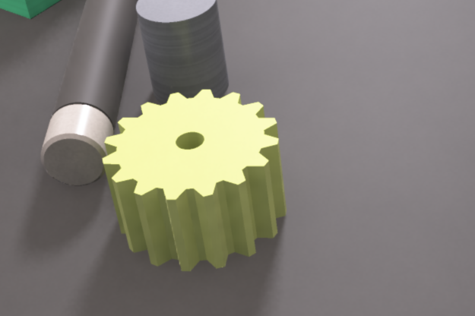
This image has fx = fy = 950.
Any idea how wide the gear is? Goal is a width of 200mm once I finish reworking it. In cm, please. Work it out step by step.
Distance from the camera ≈ 22.3 cm
Edge pixels: (110, 190), (281, 170)
Size in pixels = √((281 − 110)² + (190 − 170)²) = 172 px
Actual size = distance from the camera × size in pixels / focal length = 22.3 × 172 / 950 = 4.0 cm
